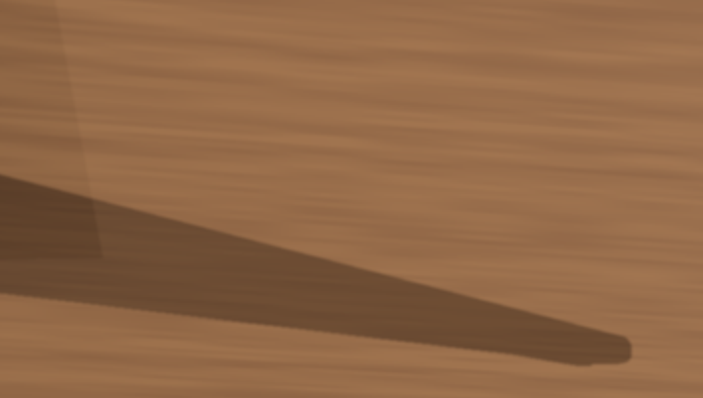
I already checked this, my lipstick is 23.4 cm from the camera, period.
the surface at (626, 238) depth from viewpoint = 12.5 cm
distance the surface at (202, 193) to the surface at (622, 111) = 5.2 cm
